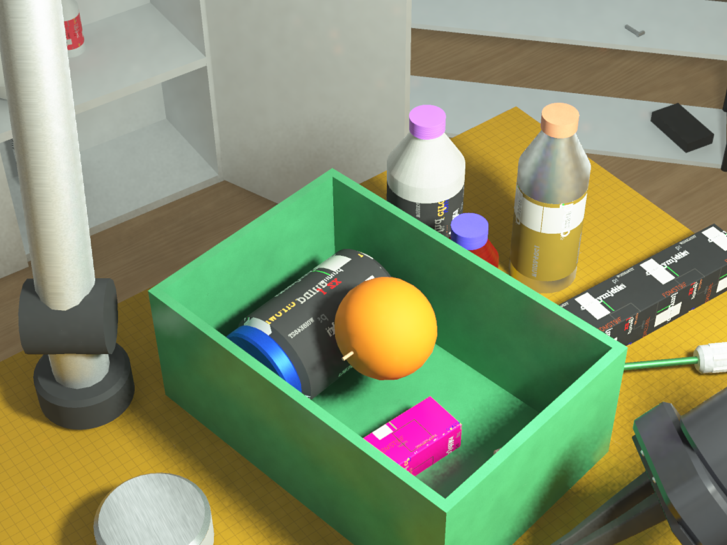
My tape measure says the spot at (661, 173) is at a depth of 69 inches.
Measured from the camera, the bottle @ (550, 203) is 32 inches away.
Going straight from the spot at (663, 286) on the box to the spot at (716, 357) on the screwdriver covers 2 inches.
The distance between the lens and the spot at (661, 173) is 69 inches.
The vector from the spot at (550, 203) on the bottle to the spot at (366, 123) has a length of 29 inches.
